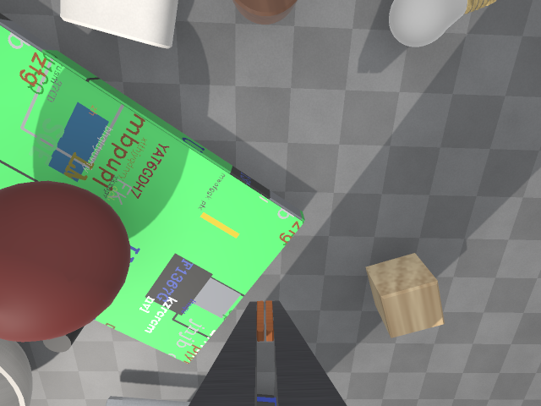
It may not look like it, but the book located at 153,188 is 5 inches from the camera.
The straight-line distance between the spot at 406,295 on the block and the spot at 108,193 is 5 inches.
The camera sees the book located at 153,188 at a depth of 5 inches.
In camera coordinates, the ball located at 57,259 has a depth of 4 inches.
